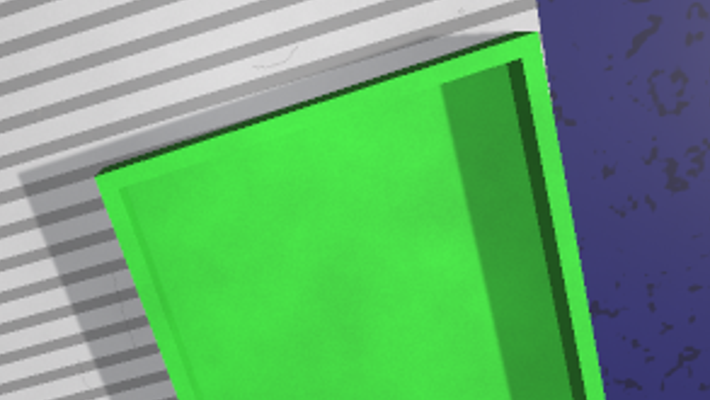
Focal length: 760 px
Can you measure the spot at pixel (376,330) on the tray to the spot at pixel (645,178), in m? Approx. 0.084m
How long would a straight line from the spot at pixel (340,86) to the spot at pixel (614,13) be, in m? Approx. 0.072m
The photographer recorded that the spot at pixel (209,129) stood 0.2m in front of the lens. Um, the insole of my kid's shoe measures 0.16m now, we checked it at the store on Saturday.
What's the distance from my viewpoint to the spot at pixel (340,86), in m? Approx. 0.204m
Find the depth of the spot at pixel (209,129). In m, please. 0.2m
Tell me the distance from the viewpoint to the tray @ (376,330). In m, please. Approx. 0.217m
